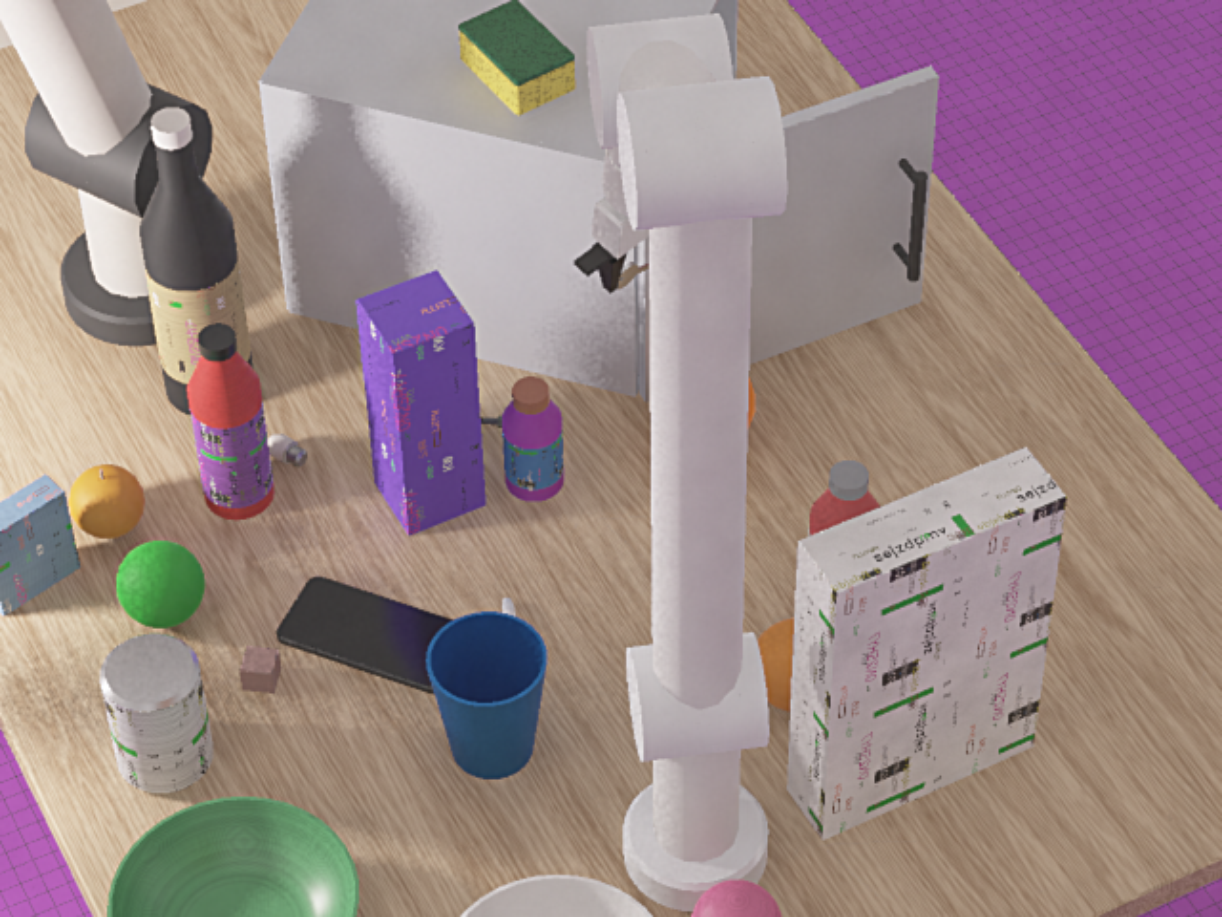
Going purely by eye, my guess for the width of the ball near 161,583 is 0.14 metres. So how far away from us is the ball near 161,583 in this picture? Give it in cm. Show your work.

True size ≈ 6.7 cm
Endpoints: (117, 584), (203, 584)
Size in pixels = 203 − 117 = 86 px
Focal length ≈ 3310 px
Distance from the camera = focal length × true size ÷ size in pixels = 3310 × 6.7 ÷ 86 = 257.9 cm
